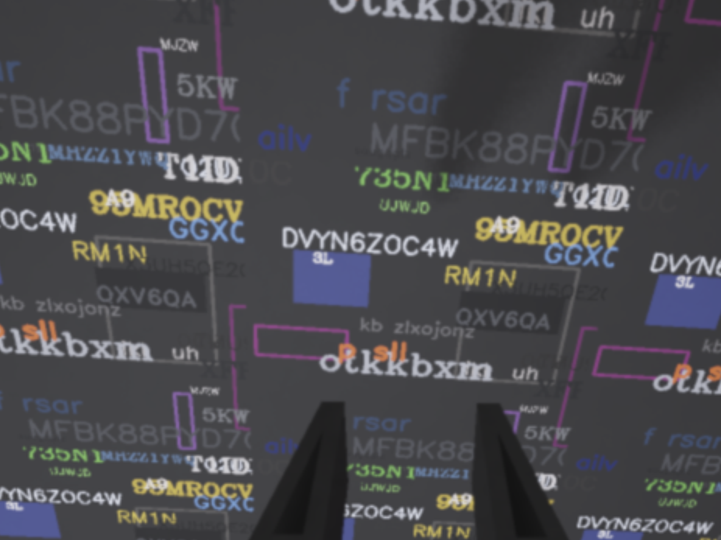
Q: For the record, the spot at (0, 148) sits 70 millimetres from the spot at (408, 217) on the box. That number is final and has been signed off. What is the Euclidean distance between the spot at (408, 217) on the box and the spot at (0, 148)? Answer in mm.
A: 70 millimetres.
